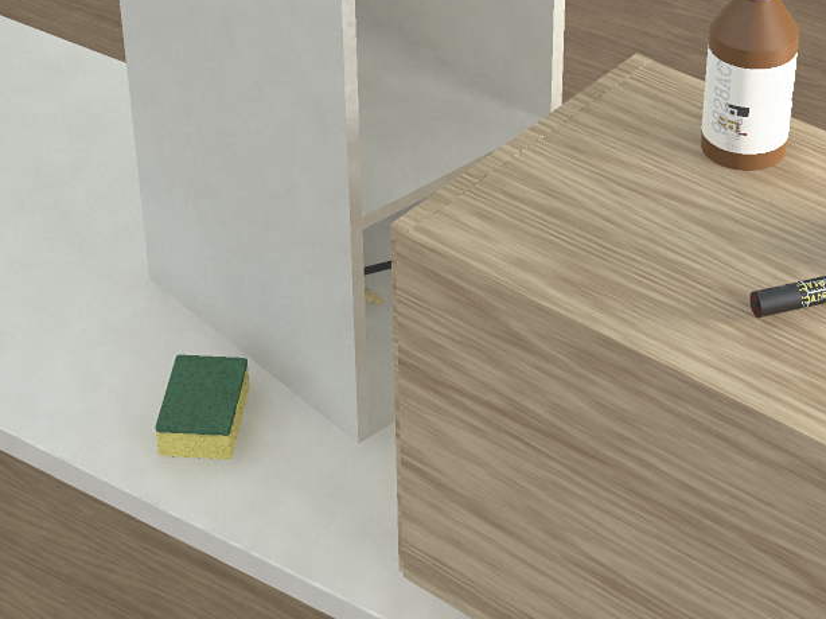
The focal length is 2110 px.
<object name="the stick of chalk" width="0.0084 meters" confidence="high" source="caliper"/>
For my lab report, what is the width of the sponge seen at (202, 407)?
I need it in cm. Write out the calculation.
Depth ~ 181.6 cm
Edges: (161, 404), (243, 409)
Apparent size = sqrt((243 - 161)**2 + (409 - 404)**2) = 82 px
Real size = depth * apparent size / focal length = 181.6 * 82 / 2110 = 7.1 cm
